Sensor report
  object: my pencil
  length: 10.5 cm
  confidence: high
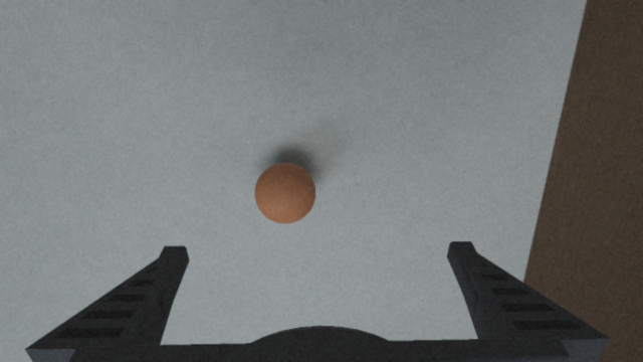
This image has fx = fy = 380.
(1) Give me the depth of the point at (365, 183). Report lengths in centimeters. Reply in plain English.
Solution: I'd say 27.3 cm.
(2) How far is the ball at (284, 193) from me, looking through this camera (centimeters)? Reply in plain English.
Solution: It's roughly 23.1 cm from the lens.
